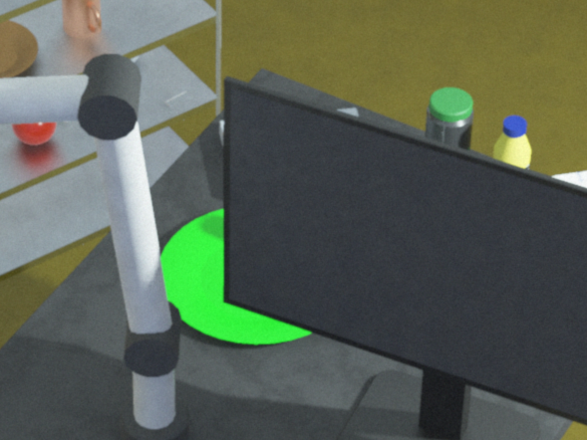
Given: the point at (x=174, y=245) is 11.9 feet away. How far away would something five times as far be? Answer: 59.5 feet.
